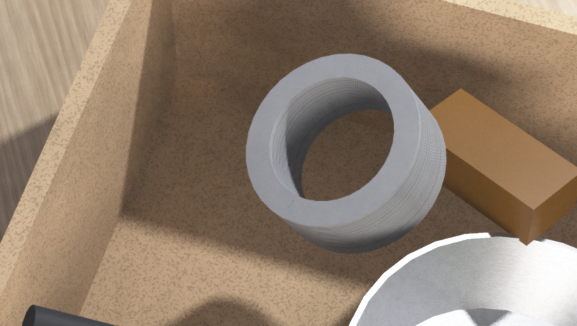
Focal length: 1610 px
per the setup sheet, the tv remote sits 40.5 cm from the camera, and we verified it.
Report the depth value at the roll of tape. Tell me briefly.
Roughly 95.2 cm from the viewpoint.
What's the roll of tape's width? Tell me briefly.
Around 11.6 cm across.
